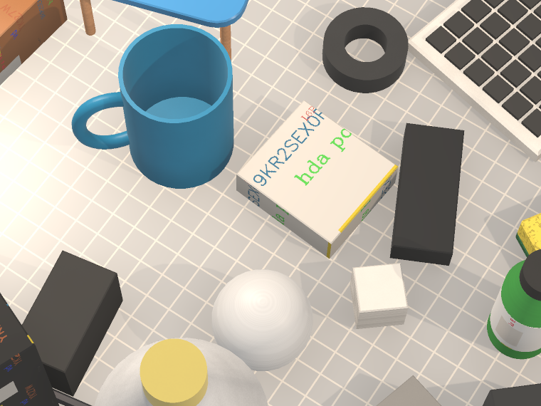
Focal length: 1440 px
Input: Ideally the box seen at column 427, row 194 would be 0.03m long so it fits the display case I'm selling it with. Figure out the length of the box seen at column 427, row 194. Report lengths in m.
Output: 0.099m
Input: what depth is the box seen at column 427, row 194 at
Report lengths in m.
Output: 0.996m
